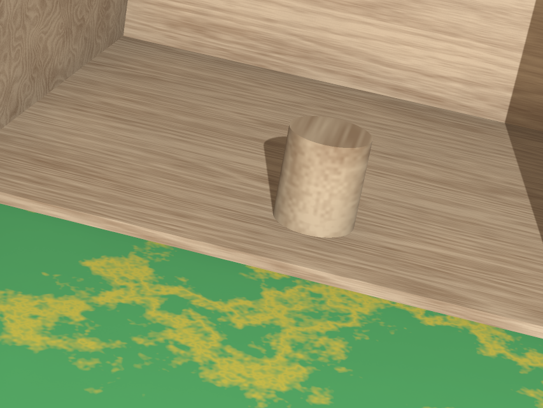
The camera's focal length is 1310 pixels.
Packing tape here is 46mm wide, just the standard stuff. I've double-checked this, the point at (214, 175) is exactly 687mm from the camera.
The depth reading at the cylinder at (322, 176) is 625mm.
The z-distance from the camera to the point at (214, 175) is 687mm.
